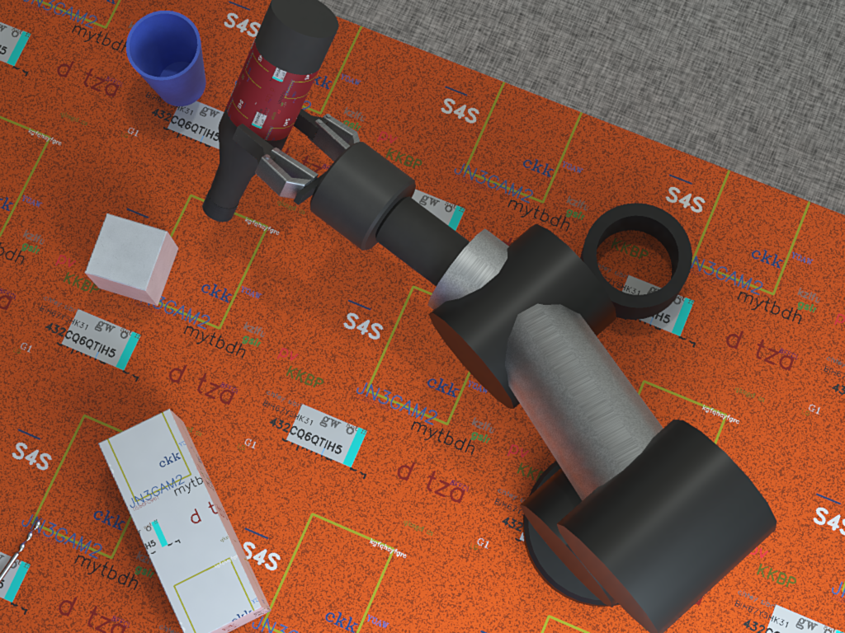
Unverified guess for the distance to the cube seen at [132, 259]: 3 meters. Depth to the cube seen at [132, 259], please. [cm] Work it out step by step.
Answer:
True size: about 7.4 cm
Opposite edges: (95, 246), (168, 272)
Size in the image = sqrt((168 - 95)^2 + (272 - 246)^2) = 77 px
Focal length: about 1540 px
Distance = focal length * true size / size in the image = 1540 * 7.4 / 77 = 148.0 cm
